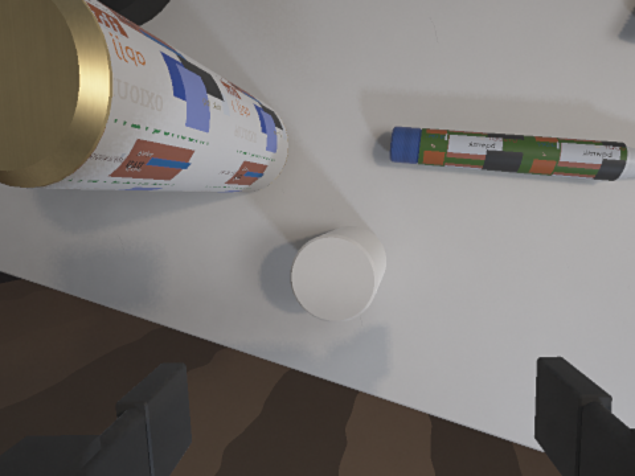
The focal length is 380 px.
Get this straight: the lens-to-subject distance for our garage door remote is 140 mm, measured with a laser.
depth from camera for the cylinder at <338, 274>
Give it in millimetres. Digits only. 166
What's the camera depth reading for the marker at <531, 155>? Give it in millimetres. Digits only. 169
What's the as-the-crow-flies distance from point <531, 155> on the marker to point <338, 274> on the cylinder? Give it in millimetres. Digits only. 106
